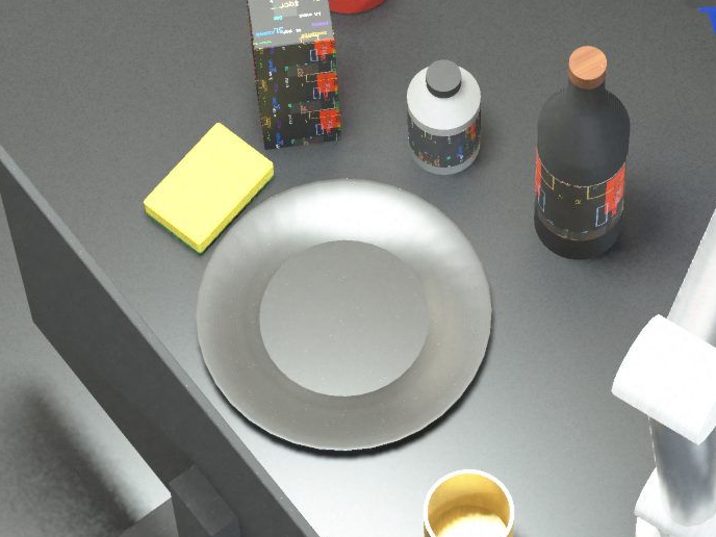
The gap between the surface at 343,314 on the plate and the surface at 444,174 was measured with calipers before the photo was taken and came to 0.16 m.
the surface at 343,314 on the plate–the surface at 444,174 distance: 0.16 m.
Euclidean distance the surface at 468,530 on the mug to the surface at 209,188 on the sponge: 0.38 m.
